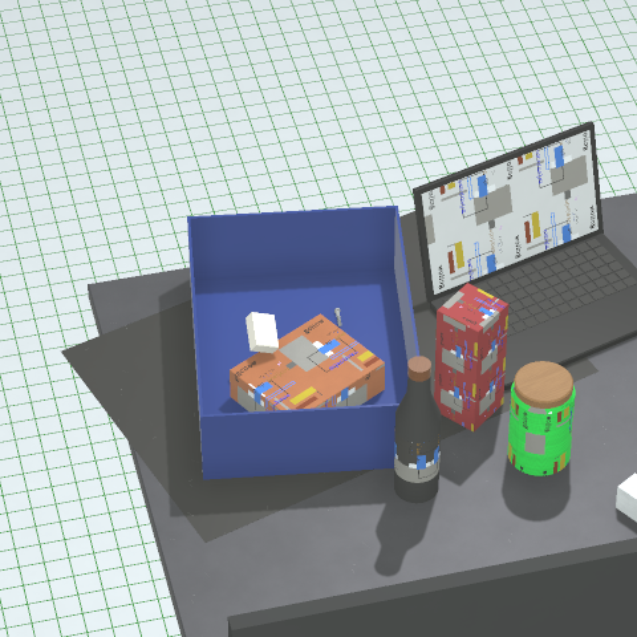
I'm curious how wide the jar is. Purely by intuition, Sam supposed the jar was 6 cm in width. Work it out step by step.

Depth ≈ 381.2 cm
Opposite edges: (509, 416), (573, 420)
Apparent size = √((573 − 509)² + (420 − 416)²) = 64 px
Focal length ≈ 2860 px
Actual size = depth × apparent size / focal length = 381.2 × 64 / 2860 = 8.5 cm
